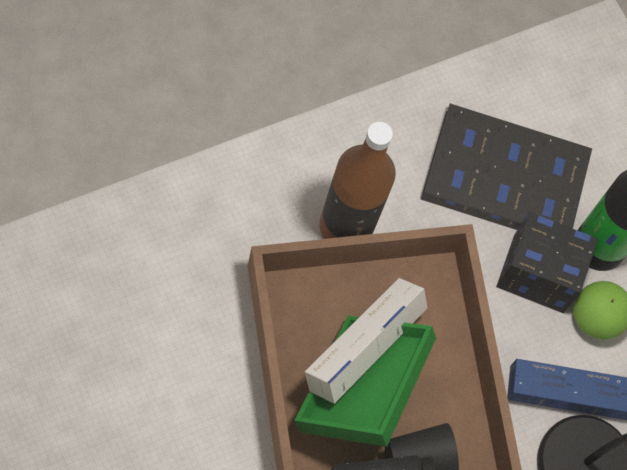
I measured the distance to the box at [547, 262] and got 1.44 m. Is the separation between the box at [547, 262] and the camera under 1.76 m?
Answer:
yes
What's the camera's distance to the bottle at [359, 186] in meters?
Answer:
1.36
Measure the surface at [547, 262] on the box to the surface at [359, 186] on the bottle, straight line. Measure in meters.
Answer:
0.21
